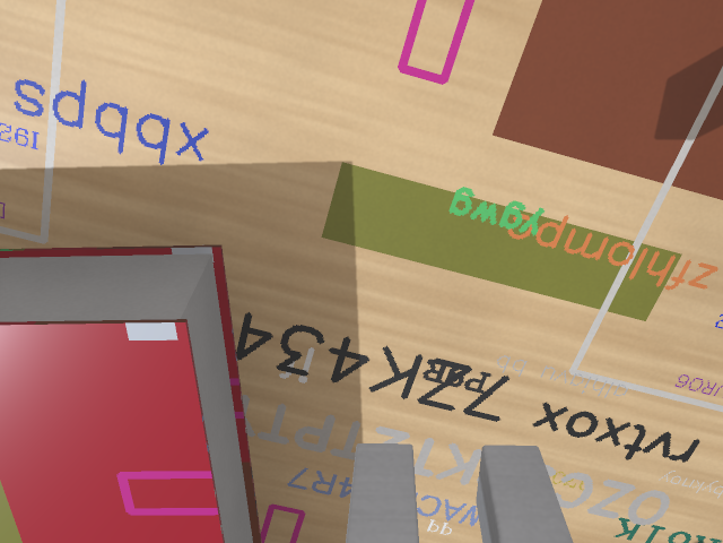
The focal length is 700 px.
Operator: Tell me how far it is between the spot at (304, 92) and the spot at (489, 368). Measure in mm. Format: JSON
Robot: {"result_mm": 71}
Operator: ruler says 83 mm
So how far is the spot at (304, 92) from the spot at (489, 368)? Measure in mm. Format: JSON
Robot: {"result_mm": 83}
